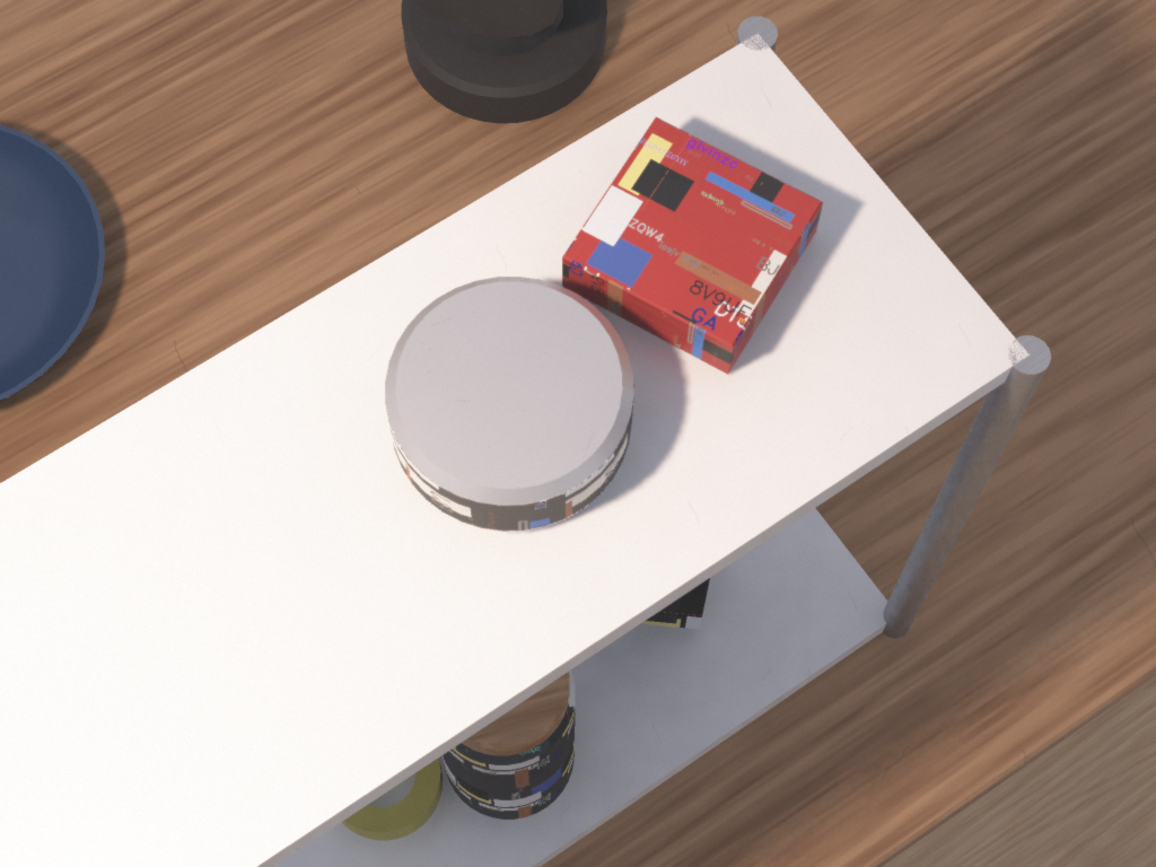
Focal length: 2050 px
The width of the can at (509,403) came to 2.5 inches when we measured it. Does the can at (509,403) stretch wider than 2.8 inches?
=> No.
